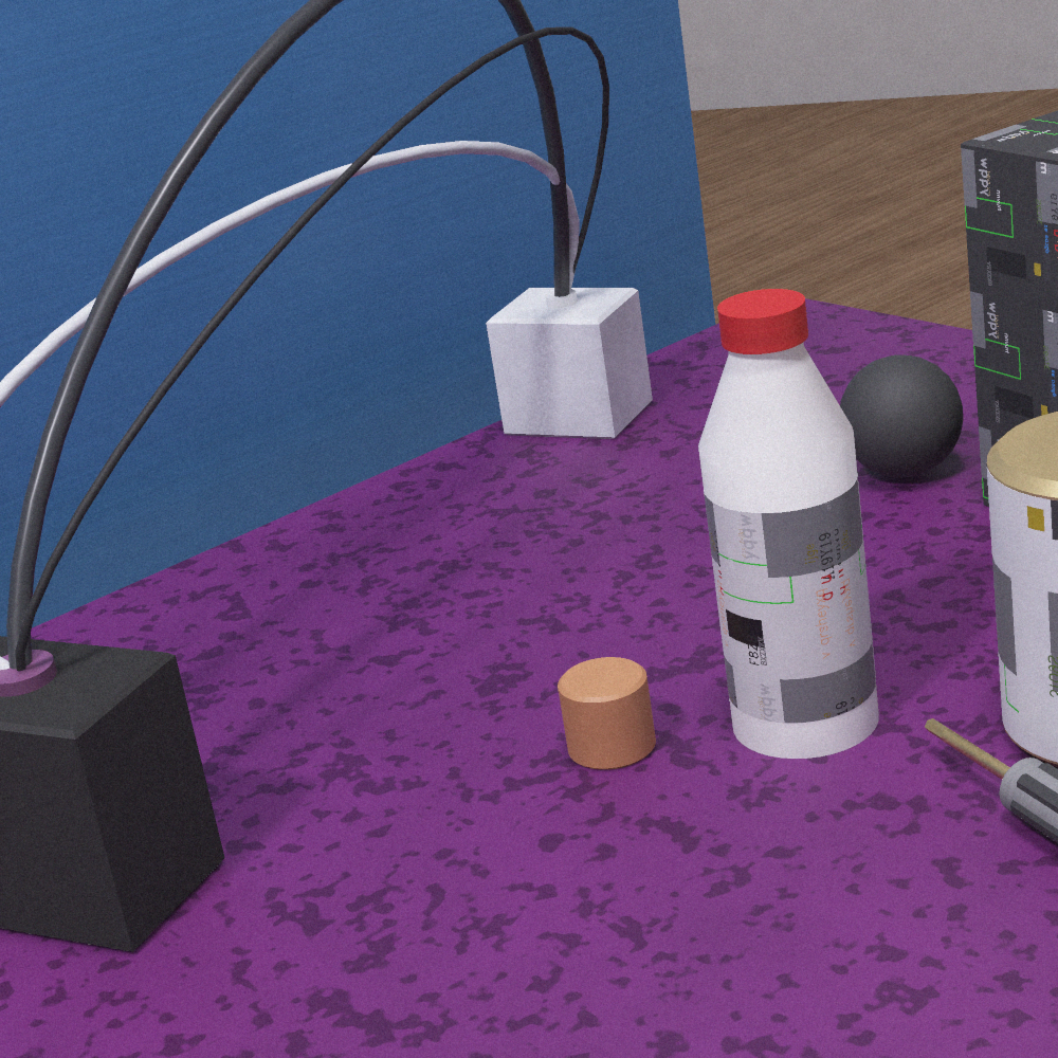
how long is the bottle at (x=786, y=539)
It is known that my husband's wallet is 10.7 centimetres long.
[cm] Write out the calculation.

Distance from the camera: about 73.1 cm
Edges: (759, 289), (811, 756)
Apparent size = sqrt((811 - 759)^2 + (756 - 289)^2) = 470 px
Focal length: about 2070 px
Real size = distance from the camera * apparent size / focal length = 73.1 * 470 / 2070 = 16.6 cm
